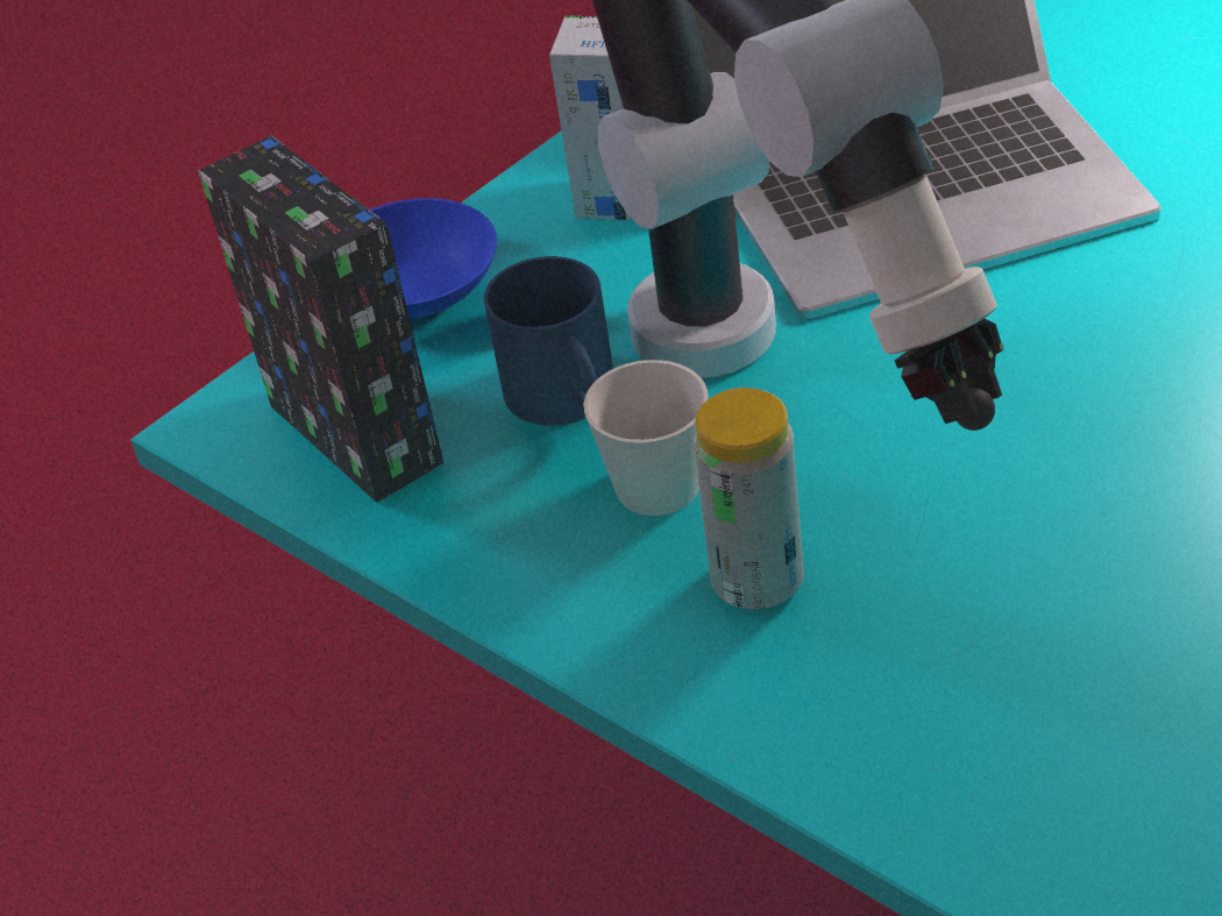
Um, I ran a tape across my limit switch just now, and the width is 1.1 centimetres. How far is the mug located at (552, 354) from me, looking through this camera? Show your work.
Physical size ~ 8.3 cm
Opposite edges: (495, 352), (607, 329)
Size in pixels = sqrt((607 - 495)**2 + (352 - 329)**2) = 114 px
Focal length ~ 2050 px
Depth = focal length * physical size / size in pixels = 2050 * 8.3 / 114 = 149.3 cm
